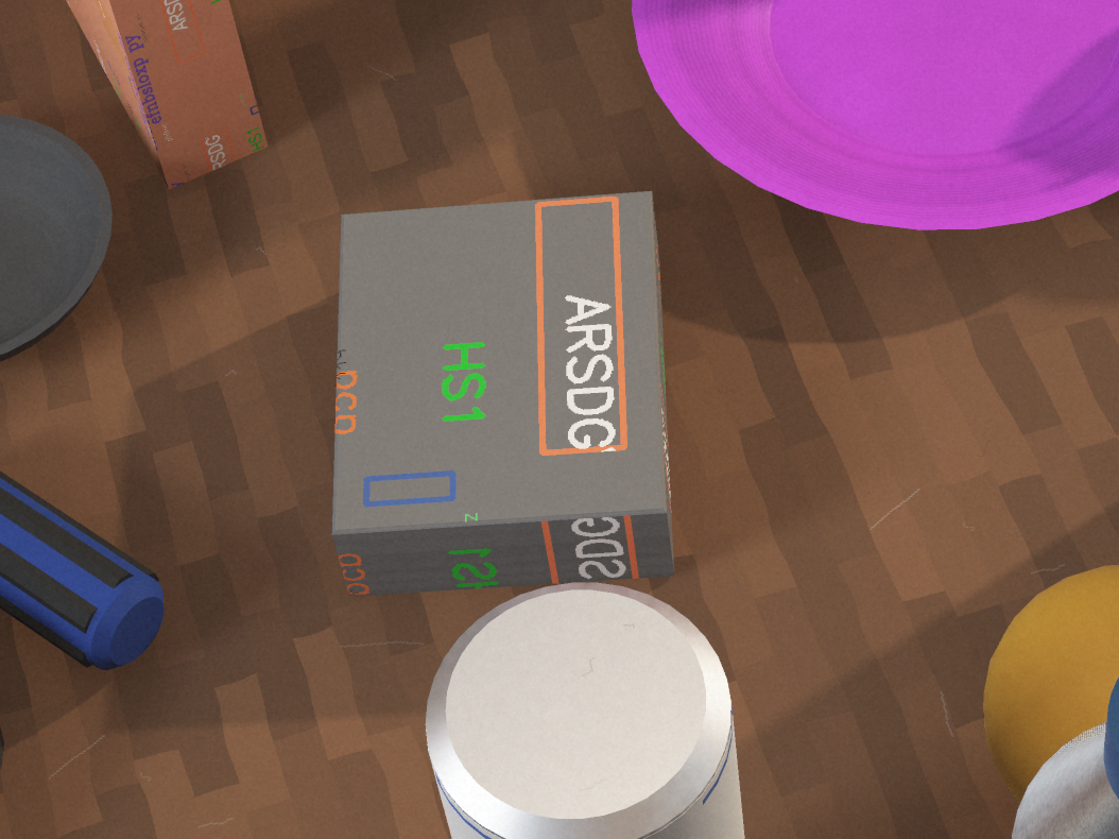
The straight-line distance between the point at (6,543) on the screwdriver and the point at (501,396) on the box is 11.7cm.
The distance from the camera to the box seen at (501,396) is 69.2cm.
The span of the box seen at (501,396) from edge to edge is 7.5cm.
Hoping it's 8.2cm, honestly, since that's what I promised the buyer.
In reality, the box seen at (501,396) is 7.5cm wide.
